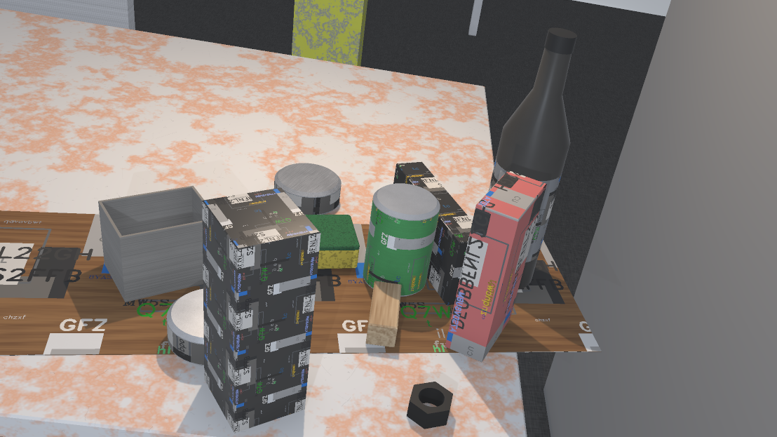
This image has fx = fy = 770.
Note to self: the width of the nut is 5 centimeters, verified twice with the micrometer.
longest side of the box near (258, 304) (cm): 27
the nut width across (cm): 5
